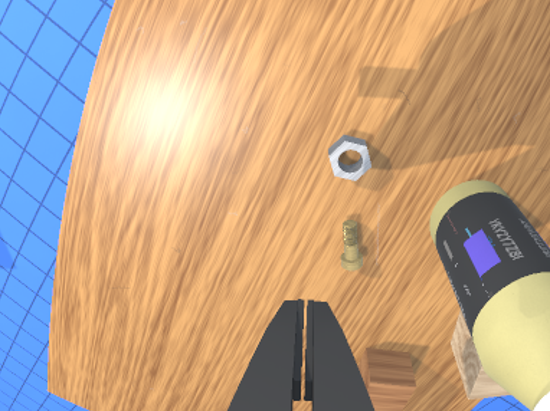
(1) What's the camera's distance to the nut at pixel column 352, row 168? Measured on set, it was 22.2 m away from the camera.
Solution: That 22.2 m doesn't fit this picture. I'd estimate 22.2 cm.
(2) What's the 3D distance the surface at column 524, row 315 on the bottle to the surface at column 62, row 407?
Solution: around 40.8 cm
